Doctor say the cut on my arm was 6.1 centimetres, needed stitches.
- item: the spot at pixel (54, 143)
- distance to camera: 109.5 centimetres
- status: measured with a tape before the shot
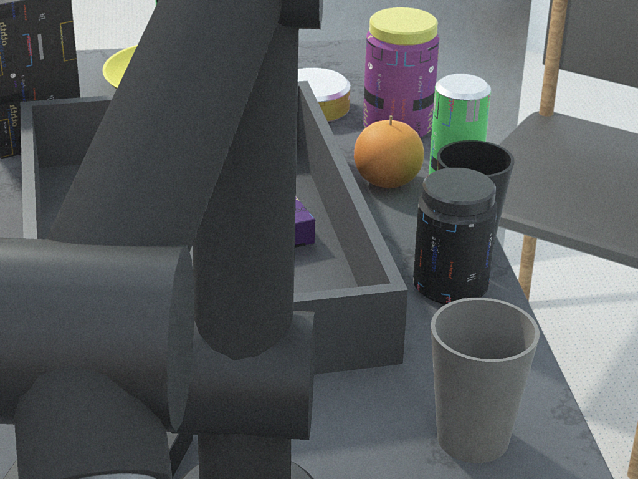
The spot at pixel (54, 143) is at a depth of 109.5 centimetres.
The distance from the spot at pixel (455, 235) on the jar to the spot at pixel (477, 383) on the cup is 17.7 centimetres.
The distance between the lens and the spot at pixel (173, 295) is 43.3 centimetres.
